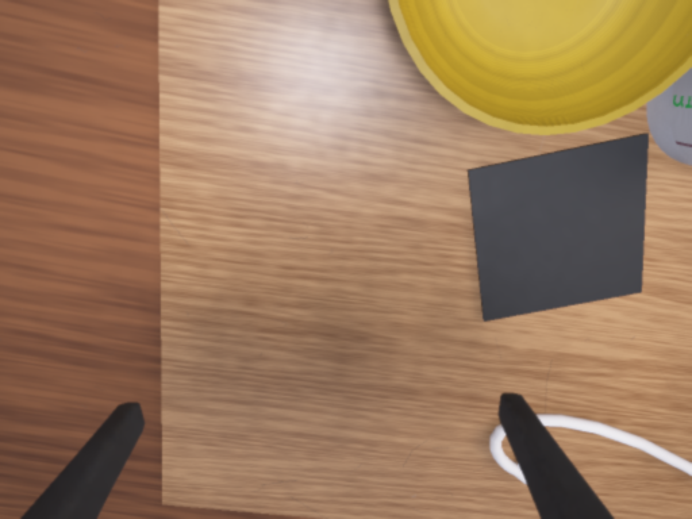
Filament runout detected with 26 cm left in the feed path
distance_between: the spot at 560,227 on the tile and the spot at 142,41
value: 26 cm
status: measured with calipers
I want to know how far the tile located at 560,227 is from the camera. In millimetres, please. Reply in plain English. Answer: The depth is 284 millimetres.
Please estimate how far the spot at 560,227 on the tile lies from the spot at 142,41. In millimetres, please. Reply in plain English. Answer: I get 260 millimetres.
